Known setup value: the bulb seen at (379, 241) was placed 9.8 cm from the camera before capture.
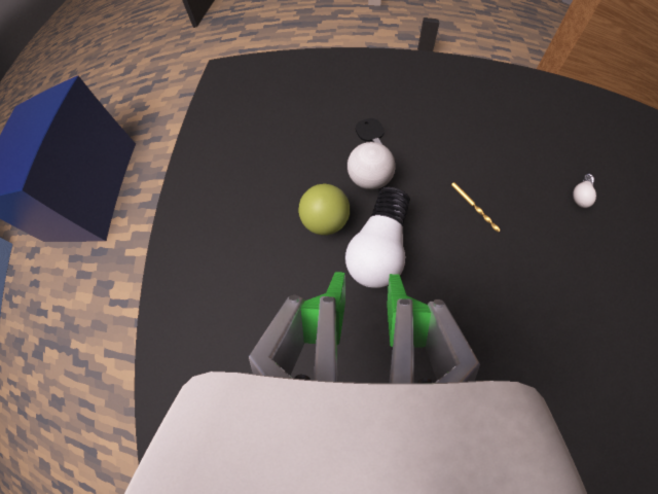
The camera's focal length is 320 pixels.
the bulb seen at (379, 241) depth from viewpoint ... 9.8 cm
